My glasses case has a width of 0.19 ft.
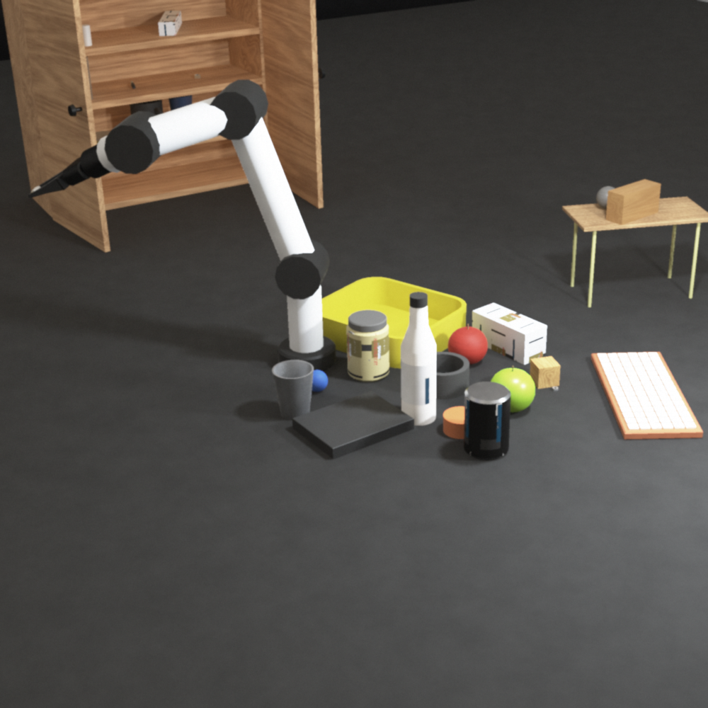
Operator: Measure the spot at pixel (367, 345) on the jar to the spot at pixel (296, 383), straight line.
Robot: around 0.6 ft
